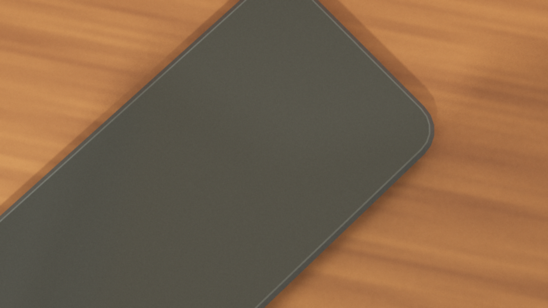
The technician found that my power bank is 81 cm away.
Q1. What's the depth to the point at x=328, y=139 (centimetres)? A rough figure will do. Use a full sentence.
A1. The point at x=328, y=139 sits 25 cm from the camera.

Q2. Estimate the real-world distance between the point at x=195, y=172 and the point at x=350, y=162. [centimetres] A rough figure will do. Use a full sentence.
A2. As the crow flies, the point at x=195, y=172 to the point at x=350, y=162 is 5 cm.

